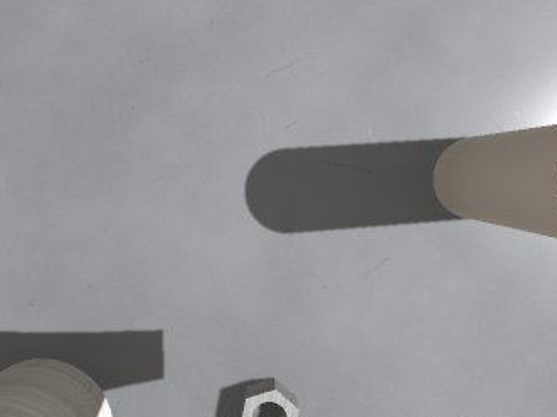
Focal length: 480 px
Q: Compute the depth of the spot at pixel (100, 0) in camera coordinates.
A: Roughly 16.5 centimetres from the viewpoint.
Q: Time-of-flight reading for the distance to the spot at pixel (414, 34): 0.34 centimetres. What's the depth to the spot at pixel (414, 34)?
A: 0.34 centimetres can't be right. It looks like about 17.3 centimetres.
